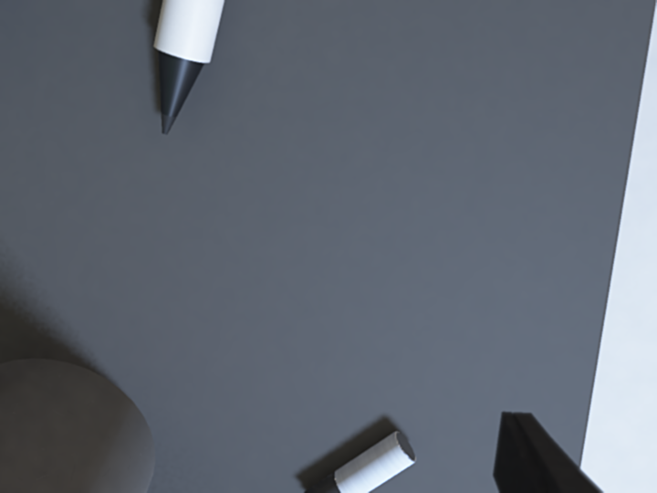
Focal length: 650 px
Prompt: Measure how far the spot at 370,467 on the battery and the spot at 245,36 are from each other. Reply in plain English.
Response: approx 6.9 inches

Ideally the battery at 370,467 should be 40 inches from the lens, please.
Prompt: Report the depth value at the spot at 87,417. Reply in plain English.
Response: Its depth is about 9.5 inches.

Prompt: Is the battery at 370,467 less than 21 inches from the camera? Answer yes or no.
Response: Yes.

